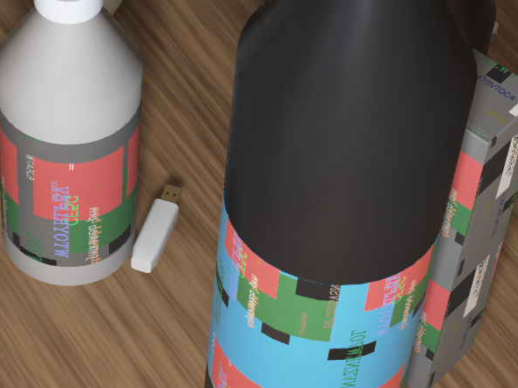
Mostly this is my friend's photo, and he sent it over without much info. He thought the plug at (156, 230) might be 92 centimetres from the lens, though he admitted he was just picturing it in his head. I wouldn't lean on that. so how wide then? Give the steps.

Depth: about 92.4 cm
Opposite edges: (144, 222), (169, 233)
Apparent span = sqrt((169 - 144)^2 + (233 - 222)^2) = 27 px
Focal length: about 1900 px
Actual span = depth * apparent span / focal length = 92.4 * 27 / 1900 = 1.3 cm
